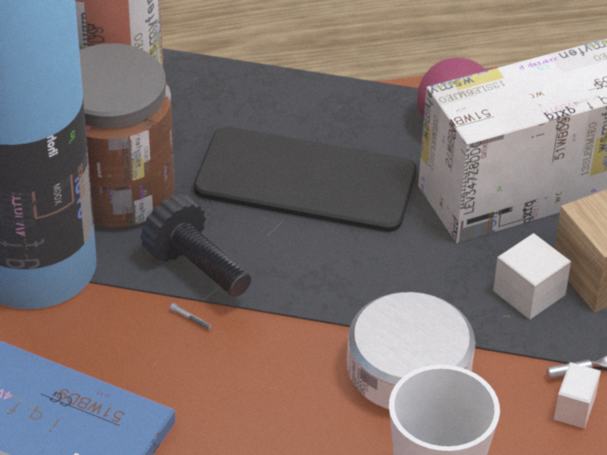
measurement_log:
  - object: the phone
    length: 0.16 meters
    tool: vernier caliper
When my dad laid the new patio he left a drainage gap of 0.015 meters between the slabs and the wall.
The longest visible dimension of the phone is 0.16 meters.
